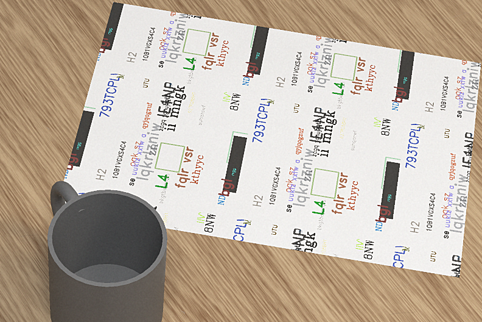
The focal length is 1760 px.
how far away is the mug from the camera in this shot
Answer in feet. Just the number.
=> 4.1
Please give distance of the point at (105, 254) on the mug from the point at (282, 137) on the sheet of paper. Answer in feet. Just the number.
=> 0.6
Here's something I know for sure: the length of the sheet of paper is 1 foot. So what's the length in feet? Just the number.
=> 1
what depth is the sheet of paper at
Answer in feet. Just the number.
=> 4.5
